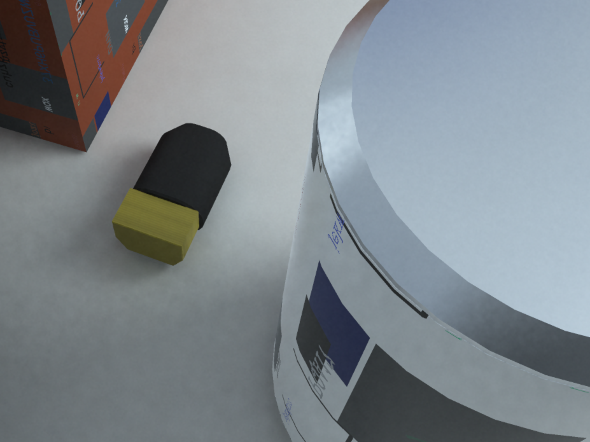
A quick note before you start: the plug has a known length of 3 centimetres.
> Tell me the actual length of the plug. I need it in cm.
3
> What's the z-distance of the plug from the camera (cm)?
14.8
